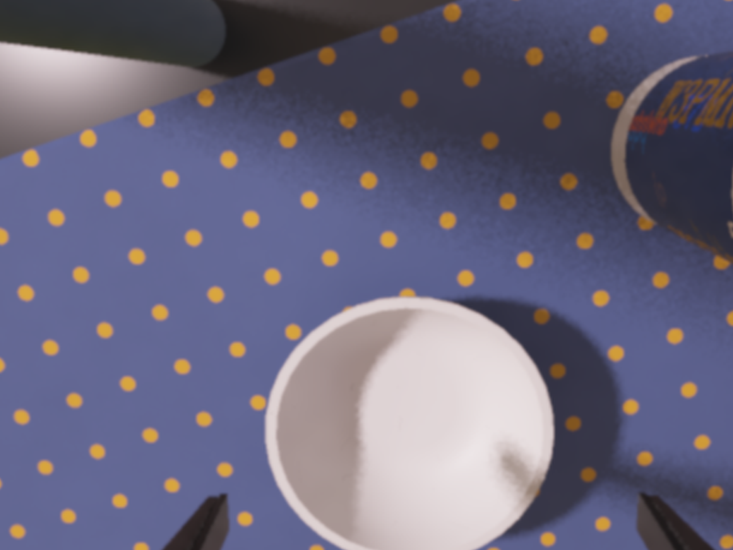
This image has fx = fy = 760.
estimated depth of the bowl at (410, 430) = 0.253 m
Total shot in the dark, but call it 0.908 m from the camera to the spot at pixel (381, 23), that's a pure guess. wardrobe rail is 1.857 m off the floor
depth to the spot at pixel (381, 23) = 0.919 m
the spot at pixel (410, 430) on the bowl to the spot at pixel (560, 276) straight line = 0.071 m
